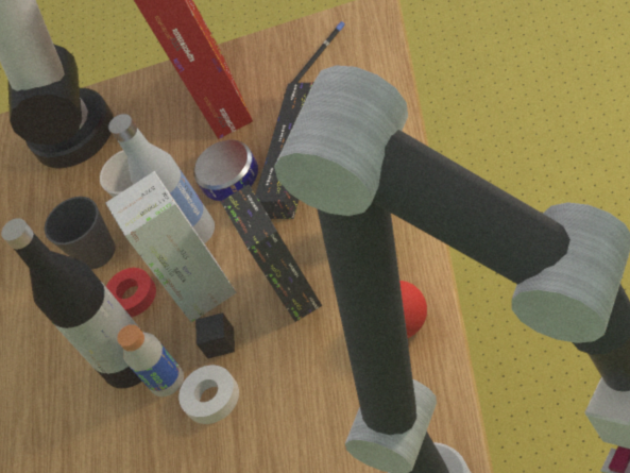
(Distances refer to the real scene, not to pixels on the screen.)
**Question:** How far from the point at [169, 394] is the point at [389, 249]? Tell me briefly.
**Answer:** About 713 millimetres apart.

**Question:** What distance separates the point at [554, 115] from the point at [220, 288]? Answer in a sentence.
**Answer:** That's roughly 1106 millimetres.

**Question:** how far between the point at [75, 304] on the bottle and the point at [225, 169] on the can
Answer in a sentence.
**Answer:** That's roughly 345 millimetres.

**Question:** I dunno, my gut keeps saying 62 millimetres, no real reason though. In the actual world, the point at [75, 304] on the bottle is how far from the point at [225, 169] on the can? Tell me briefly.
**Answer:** Roughly 345 millimetres.

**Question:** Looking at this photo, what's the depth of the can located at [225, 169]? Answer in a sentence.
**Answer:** I'd estimate 1859 millimetres.

